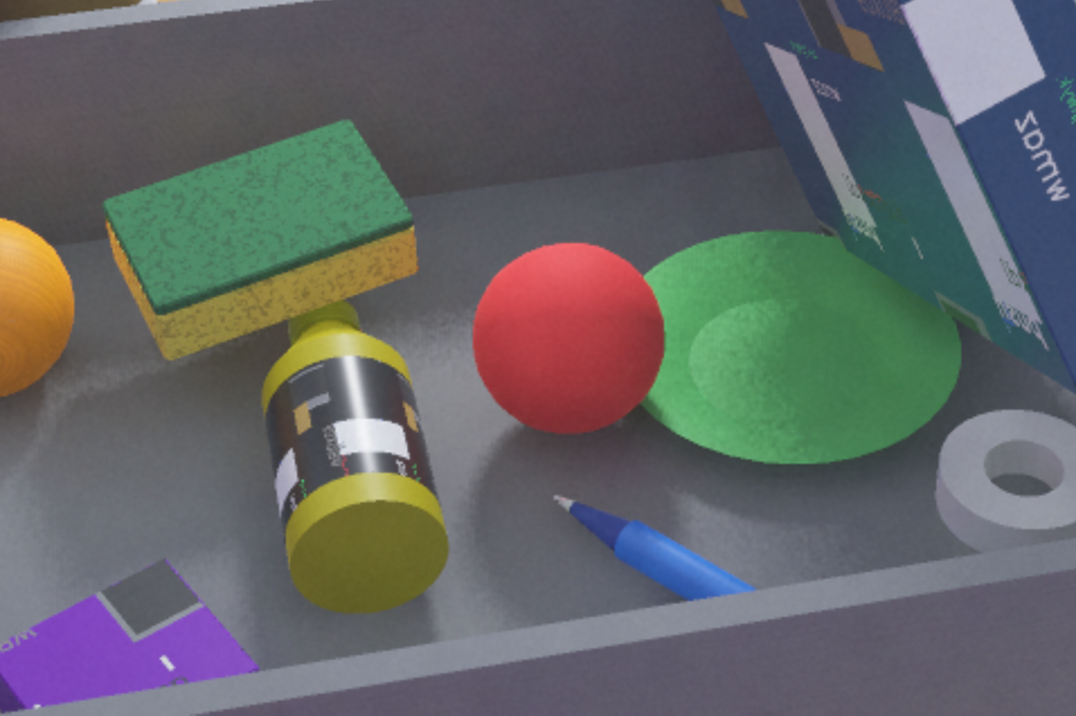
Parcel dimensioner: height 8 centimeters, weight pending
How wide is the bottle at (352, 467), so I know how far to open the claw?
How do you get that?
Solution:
Distance from the camera ≈ 98.5 cm
Edges: (275, 474), (425, 441)
Size in pixels = √((425 − 275)² + (474 − 441)²) = 154 px
Focal length ≈ 2540 px
True size = distance from the camera × size in pixels ÷ focal length = 98.5 × 154 ÷ 2540 = 6.0 cm
